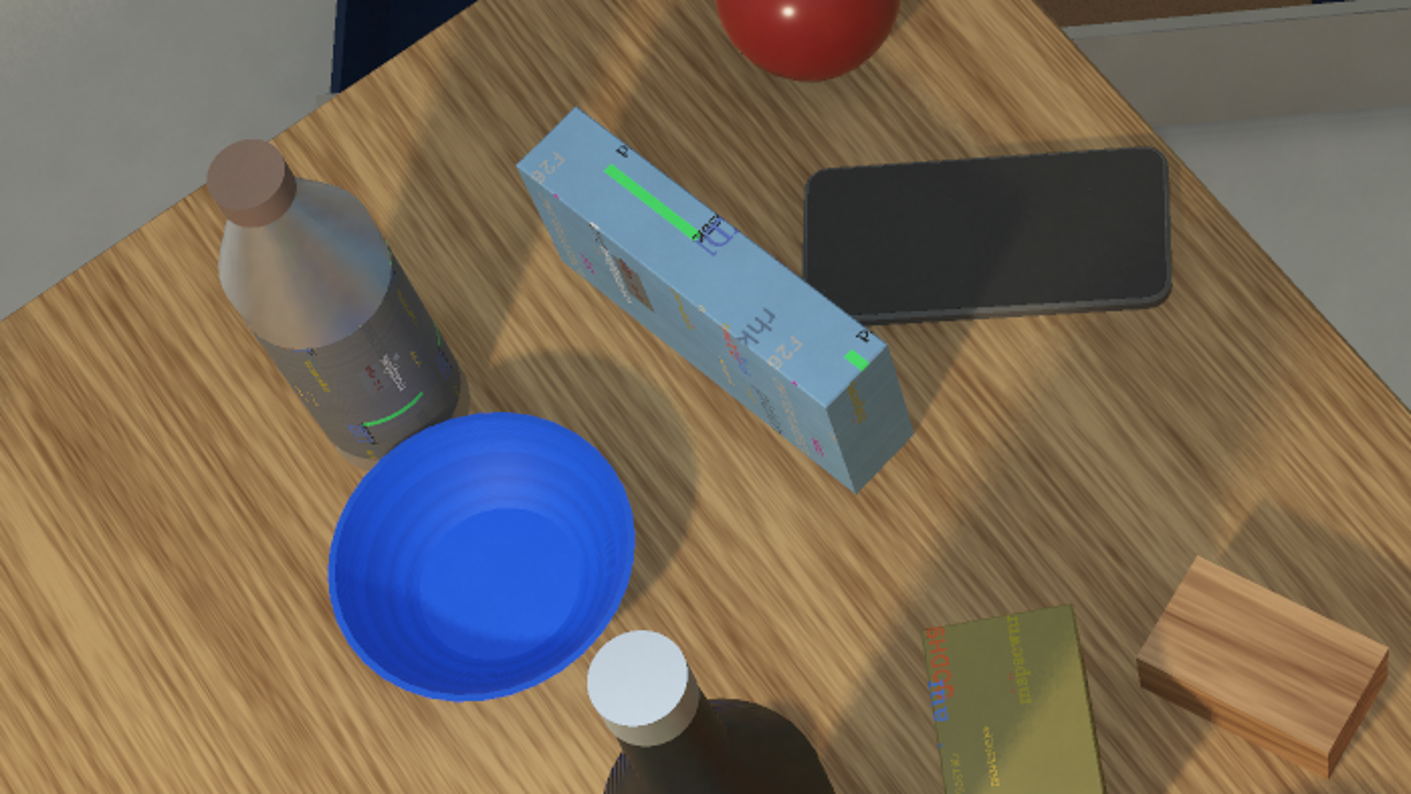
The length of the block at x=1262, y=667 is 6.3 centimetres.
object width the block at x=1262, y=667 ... 4 centimetres
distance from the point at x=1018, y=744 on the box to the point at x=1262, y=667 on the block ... 7.6 centimetres
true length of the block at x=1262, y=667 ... 6.3 centimetres
